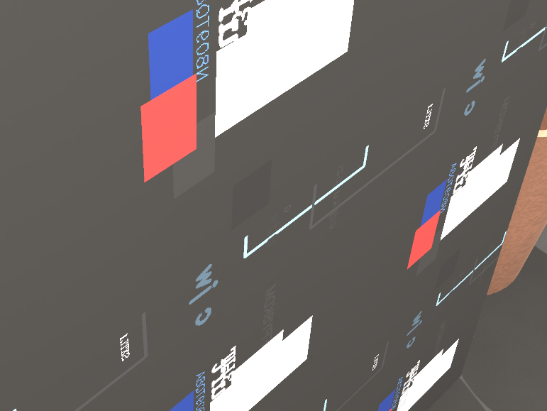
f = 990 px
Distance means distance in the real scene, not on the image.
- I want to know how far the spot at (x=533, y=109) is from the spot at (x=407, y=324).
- Approximately 2.4 in
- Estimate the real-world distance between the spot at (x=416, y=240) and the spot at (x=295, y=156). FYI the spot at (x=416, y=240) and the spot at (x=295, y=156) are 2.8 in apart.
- 2.8 in
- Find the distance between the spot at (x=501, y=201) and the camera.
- Approximately 9.9 in
